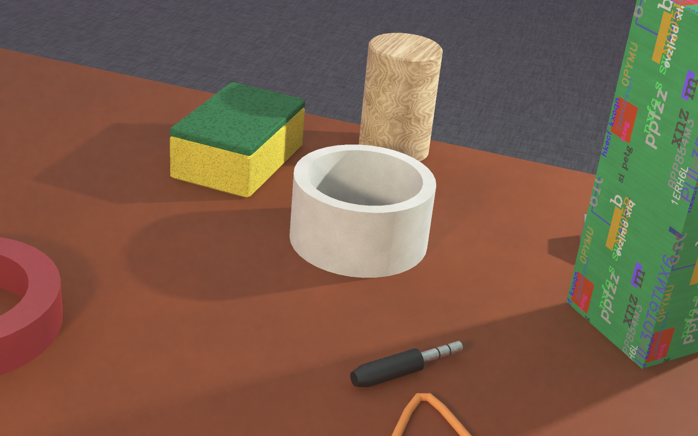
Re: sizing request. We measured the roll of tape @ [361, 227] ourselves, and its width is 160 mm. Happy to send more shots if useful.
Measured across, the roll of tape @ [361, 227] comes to 160 mm.
